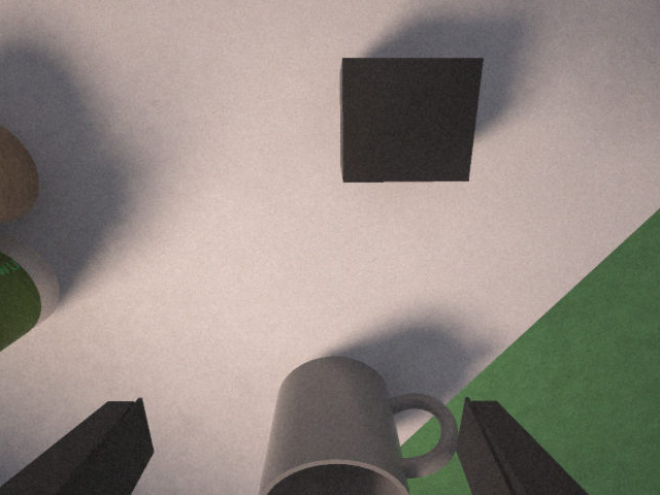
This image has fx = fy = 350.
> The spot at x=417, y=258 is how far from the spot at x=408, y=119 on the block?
About 10 centimeters.
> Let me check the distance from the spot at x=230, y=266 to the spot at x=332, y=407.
About 10.5 centimeters.
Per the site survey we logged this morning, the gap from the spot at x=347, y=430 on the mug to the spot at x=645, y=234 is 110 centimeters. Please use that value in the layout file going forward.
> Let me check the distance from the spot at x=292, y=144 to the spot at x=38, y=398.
About 25.8 centimeters.
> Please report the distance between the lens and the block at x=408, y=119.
About 14 centimeters.
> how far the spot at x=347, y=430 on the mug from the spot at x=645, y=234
110 centimeters.
